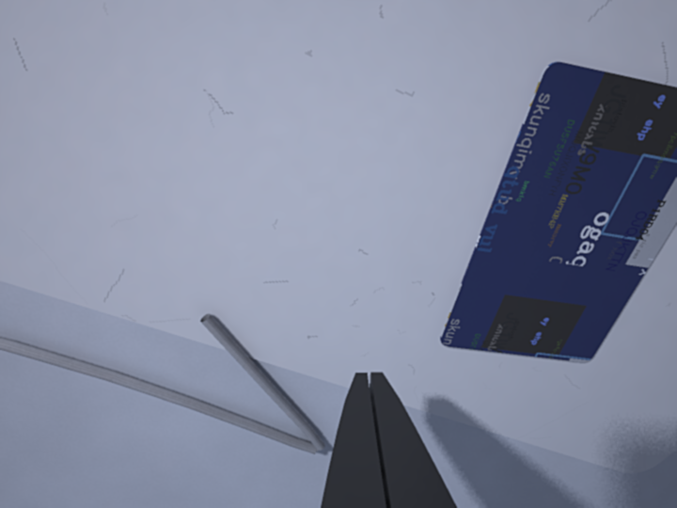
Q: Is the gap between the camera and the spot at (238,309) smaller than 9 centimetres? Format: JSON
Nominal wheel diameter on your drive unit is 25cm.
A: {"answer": false}
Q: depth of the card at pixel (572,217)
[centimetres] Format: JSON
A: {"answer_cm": 12}
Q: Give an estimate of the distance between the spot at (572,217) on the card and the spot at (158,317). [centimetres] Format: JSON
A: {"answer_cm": 12.2}
